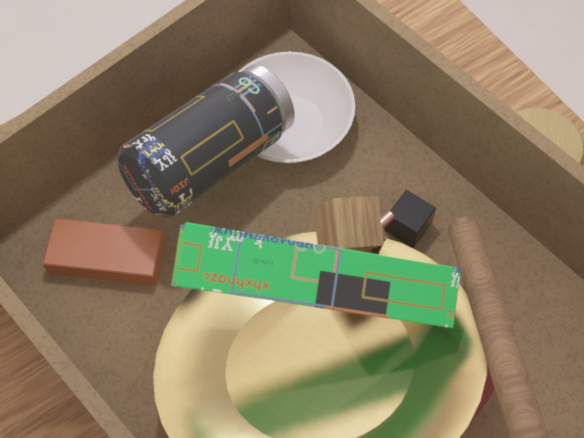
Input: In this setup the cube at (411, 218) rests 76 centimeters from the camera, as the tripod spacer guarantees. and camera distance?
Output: 76 centimeters.
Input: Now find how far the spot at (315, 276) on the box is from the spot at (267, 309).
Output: It comes to 11.2 centimeters.
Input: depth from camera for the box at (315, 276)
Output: It's 61.4 centimeters away.
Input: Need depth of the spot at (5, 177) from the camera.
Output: Depth: 73.5 centimeters.
